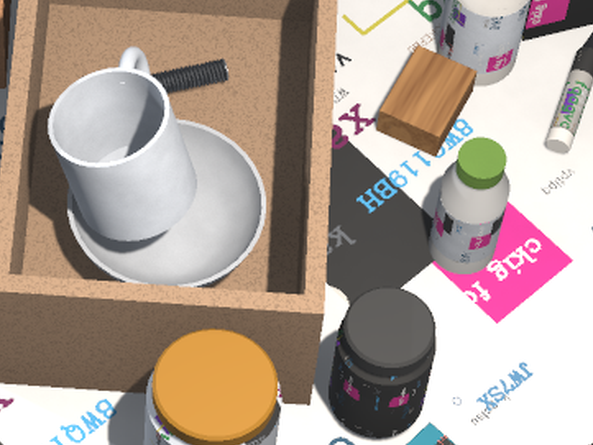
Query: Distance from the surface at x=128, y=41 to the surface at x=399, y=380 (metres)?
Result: Approx. 0.34 m.
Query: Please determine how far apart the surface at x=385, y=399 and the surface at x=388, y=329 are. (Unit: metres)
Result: Approx. 0.05 m.
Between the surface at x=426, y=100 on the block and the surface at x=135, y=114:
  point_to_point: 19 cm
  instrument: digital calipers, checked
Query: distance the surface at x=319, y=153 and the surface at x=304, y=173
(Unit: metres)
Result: Approx. 0.08 m.
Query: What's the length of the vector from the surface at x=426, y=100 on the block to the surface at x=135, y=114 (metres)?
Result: 0.19 m.
